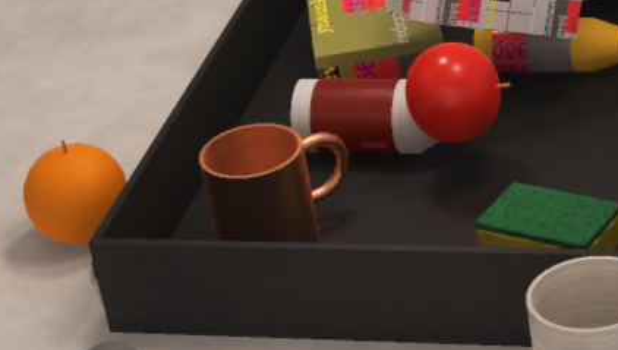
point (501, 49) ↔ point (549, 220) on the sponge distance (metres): 0.27
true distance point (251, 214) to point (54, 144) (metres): 0.29
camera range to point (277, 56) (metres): 1.96
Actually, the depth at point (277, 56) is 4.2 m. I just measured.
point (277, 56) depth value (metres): 4.2
